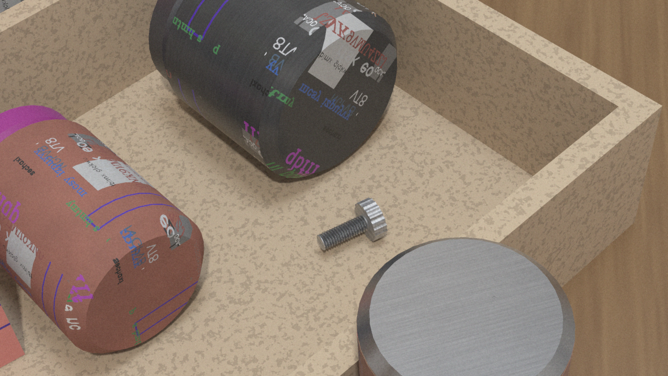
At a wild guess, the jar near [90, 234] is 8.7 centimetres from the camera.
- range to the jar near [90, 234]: 41.8 centimetres
